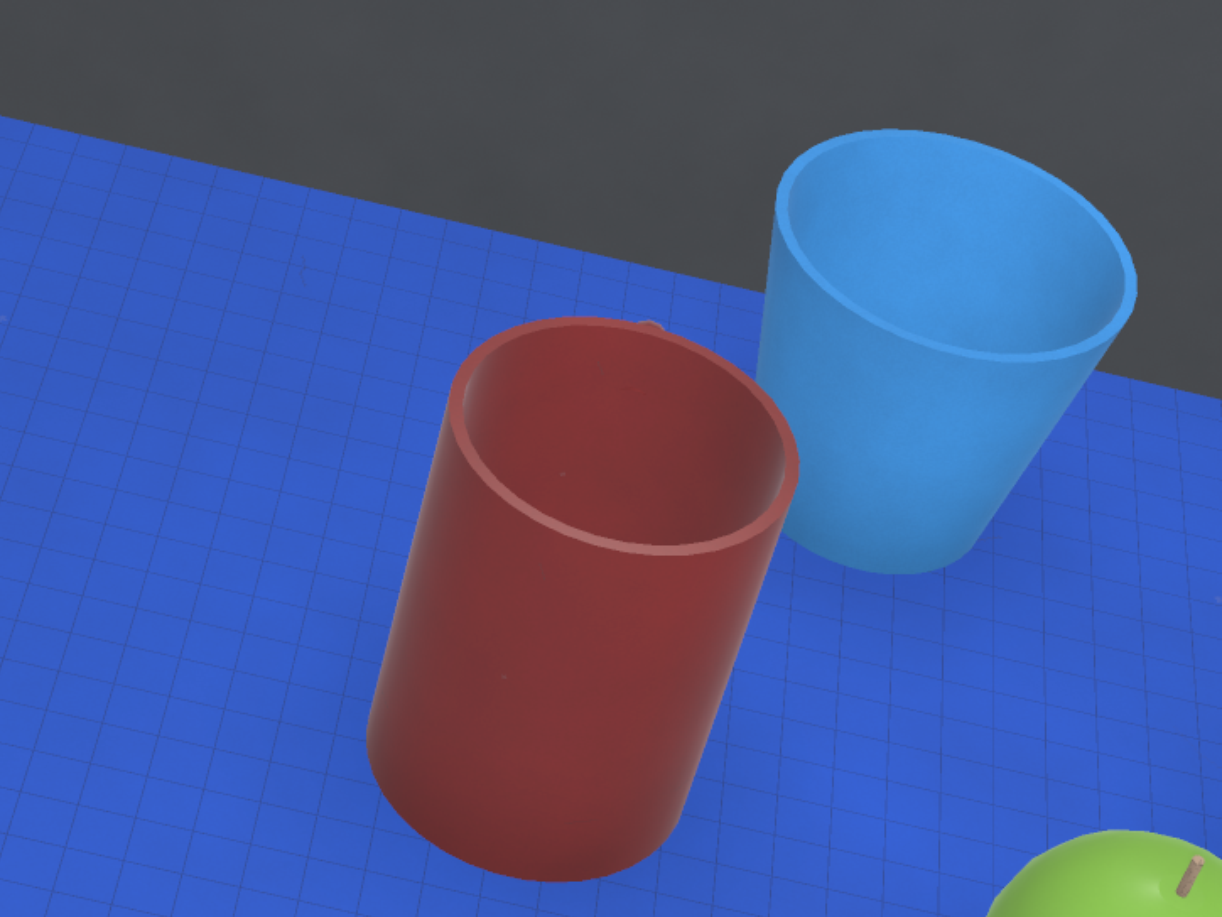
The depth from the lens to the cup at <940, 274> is 83.3 centimeters.
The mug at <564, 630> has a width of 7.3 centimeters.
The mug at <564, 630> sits 66.8 centimeters from the camera.
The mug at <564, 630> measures 7.3 centimeters across.
